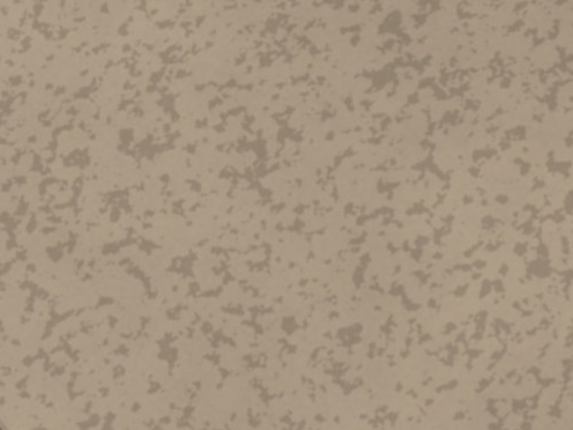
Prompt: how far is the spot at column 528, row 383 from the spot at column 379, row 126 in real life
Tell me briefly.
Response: Around 48 mm, point to point.

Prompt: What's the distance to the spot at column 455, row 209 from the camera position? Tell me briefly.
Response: Roughly 364 mm.

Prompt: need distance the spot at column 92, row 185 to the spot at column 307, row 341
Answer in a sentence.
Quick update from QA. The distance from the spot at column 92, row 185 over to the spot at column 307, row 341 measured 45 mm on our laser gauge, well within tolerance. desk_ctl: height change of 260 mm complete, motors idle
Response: I get 45 mm.

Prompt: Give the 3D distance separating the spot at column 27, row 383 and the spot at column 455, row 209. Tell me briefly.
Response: Straight line: 67 mm.

